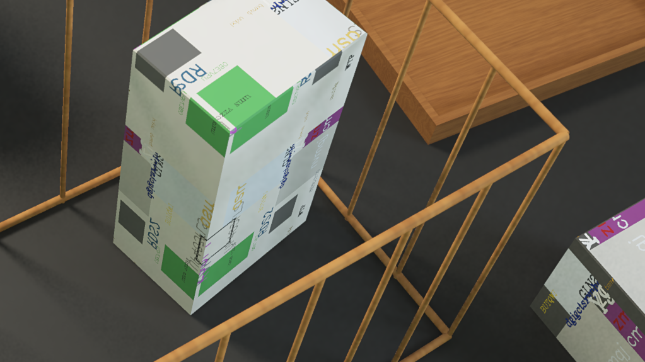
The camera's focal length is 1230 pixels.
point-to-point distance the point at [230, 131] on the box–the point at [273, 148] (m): 0.057
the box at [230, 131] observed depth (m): 0.534
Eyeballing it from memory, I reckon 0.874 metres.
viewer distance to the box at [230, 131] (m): 0.534
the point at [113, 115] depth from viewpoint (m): 0.732
